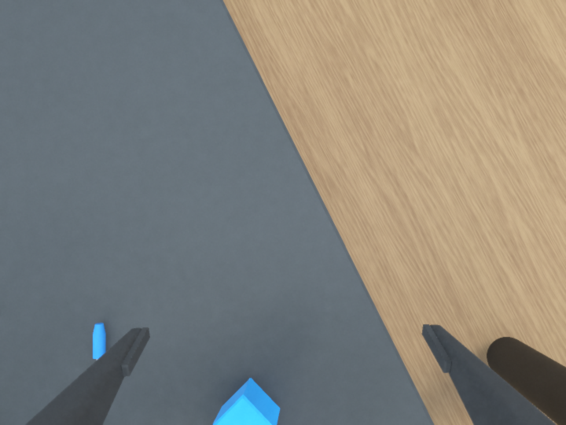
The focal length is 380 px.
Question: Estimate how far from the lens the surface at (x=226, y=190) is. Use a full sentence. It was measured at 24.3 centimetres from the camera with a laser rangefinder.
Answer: Along the camera's viewing axis, the surface at (x=226, y=190) is 24.3 centimetres out.

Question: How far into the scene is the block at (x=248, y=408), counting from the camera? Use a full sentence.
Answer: The z-distance from the camera to the block at (x=248, y=408) is 21.1 centimetres.

